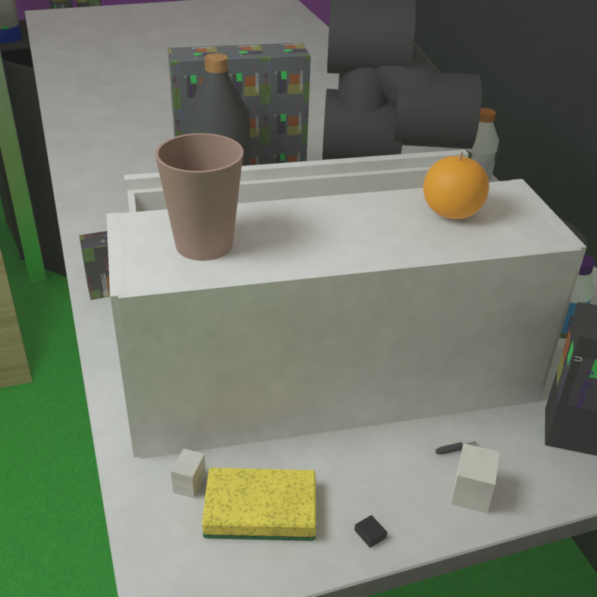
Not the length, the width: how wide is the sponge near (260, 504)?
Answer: 75 mm
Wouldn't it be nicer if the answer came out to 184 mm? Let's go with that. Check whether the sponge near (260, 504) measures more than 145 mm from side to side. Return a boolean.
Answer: False
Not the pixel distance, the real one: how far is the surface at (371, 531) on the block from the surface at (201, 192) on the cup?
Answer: 379 mm
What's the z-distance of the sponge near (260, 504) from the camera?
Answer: 790 mm
